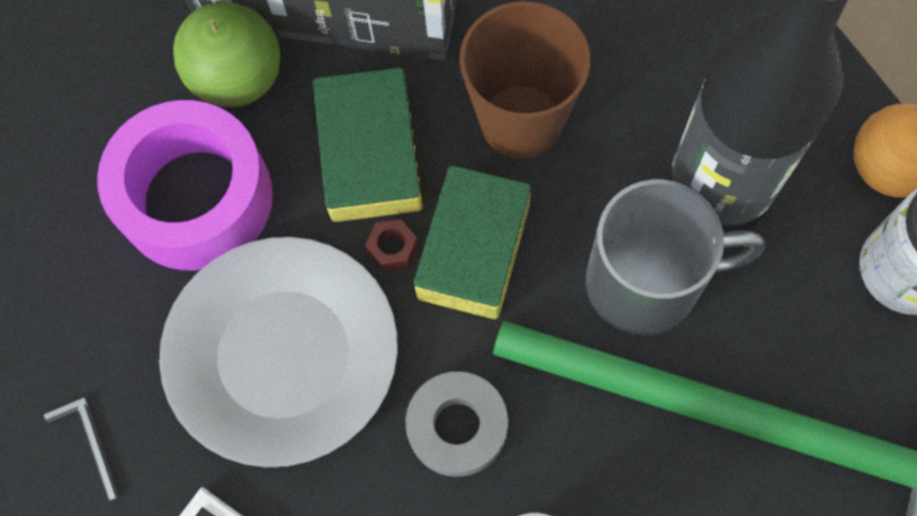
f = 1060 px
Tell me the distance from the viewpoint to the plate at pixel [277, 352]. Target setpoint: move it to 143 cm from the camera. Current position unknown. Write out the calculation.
Actual span: about 16.3 cm
Edges: (160, 352), (396, 352)
Span in the image = 396 - 160 = 236 px
Depth = focal length * actual span / span in the image = 1060 * 16.3 / 236 = 73.2 cm
